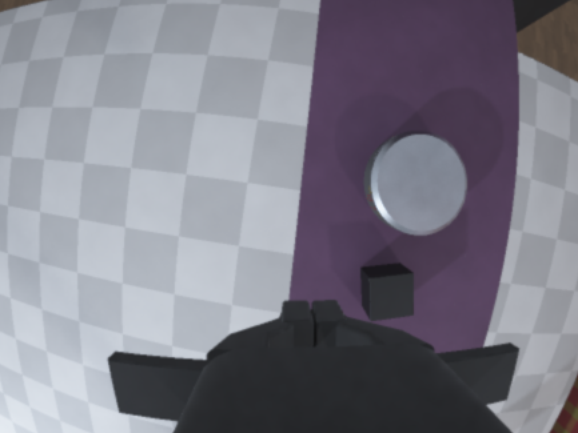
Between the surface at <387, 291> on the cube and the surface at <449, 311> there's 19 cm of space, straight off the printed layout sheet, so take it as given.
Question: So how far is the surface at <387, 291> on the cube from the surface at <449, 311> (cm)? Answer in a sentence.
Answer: Measured point to point, the surface at <387, 291> on the cube and the surface at <449, 311> are 19 cm apart.

